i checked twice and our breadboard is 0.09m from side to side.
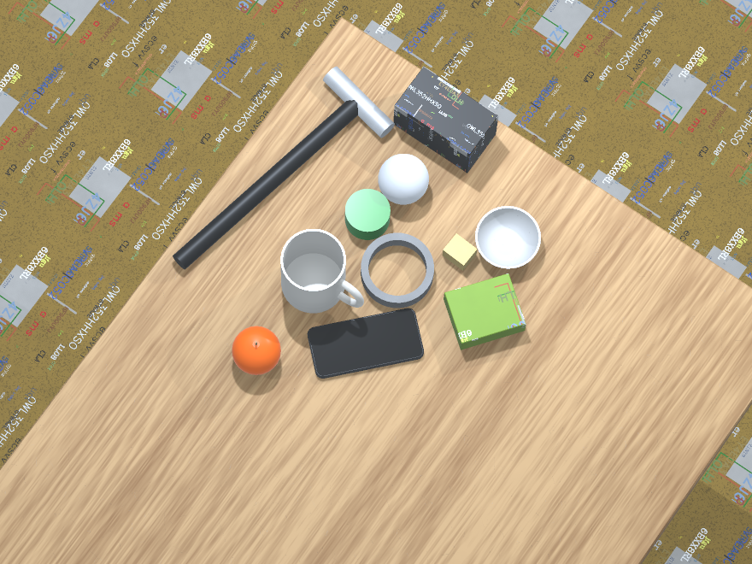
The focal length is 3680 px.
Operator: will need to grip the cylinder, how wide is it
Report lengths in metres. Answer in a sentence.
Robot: I'd put it at 0.06m.
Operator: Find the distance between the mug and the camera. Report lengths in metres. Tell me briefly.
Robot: Estimated at 4.81m.
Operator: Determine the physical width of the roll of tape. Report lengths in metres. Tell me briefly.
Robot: About 0.09m.
